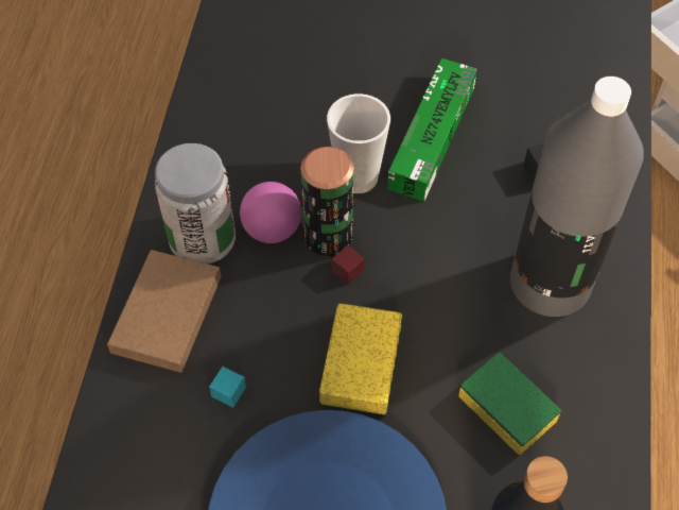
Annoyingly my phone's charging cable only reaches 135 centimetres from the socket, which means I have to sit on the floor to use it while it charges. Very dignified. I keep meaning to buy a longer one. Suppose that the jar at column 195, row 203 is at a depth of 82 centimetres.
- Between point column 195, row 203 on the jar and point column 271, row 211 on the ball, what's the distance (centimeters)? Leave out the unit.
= 7.1
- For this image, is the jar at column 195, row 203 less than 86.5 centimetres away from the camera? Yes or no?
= Yes
